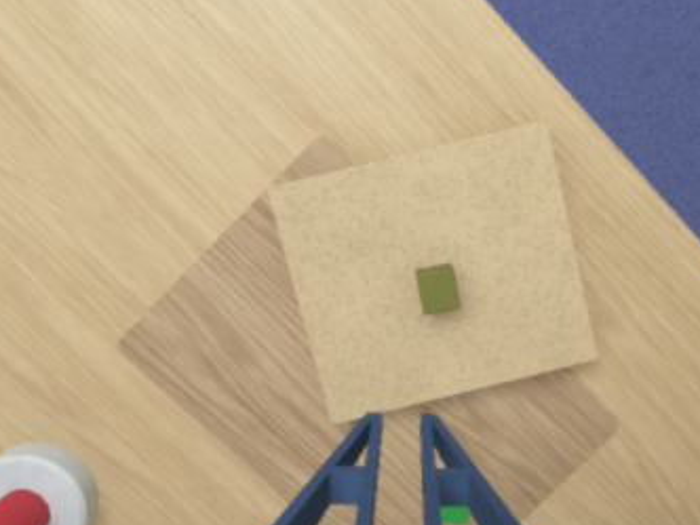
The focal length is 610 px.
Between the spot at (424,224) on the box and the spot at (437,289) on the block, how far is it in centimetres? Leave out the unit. 5
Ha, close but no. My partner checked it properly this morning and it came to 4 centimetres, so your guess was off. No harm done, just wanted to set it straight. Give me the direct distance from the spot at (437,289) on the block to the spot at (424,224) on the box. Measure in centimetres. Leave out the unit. 4
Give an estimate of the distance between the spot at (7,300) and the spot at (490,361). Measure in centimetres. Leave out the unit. 30
